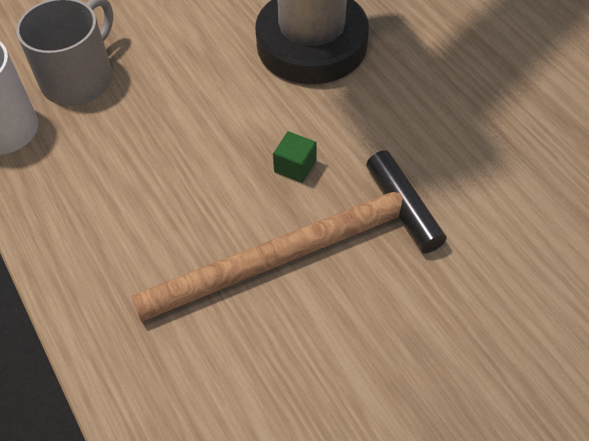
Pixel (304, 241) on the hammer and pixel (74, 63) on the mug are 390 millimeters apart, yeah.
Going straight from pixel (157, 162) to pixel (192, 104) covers 108 millimeters.
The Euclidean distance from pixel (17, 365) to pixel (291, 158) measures 1367 millimeters.
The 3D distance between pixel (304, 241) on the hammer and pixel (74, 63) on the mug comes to 390 millimeters.
